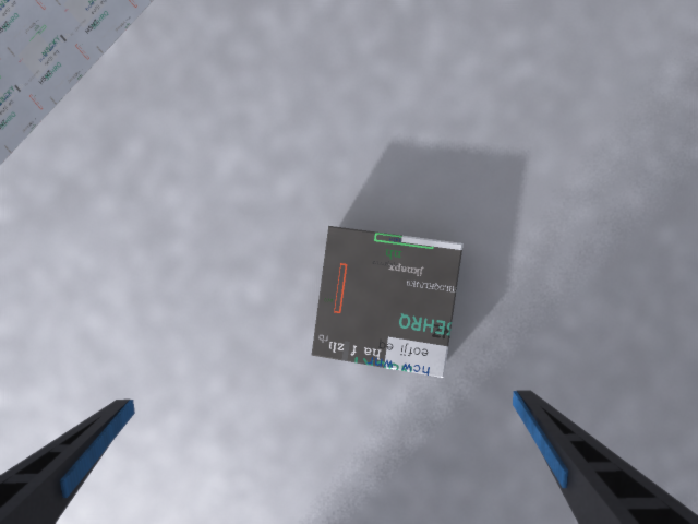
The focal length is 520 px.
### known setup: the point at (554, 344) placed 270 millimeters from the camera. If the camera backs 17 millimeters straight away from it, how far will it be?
287 millimeters.

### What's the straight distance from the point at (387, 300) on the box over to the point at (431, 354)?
33 millimeters.

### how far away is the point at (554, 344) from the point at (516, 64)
146 millimeters.

